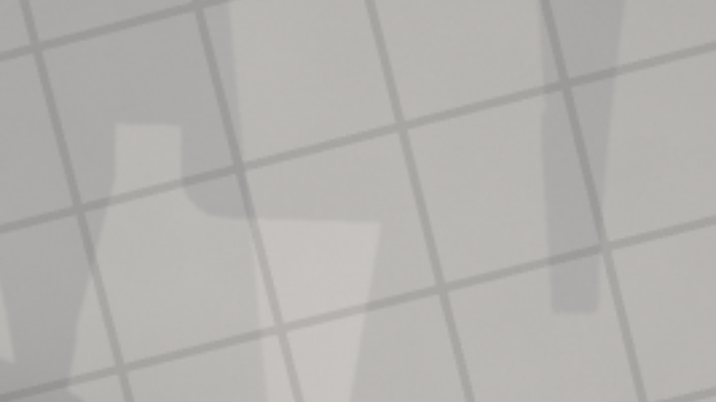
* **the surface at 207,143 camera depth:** 16.4 centimetres
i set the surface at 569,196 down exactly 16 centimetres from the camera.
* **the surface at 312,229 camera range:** 15.9 centimetres
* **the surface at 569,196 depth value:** 16 centimetres
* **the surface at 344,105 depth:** 15.9 centimetres
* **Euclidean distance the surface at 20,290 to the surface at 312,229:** 4.5 centimetres
